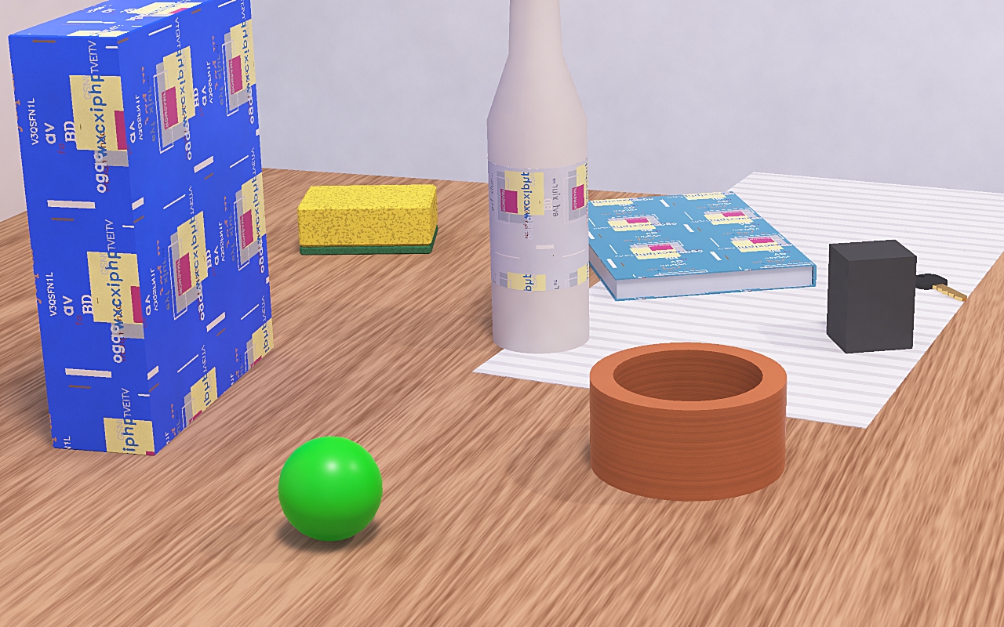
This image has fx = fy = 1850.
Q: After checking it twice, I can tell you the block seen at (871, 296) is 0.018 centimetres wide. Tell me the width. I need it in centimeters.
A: It looks closer to 5.2 centimetres, so I'd double-check that 0.018 centimetres.
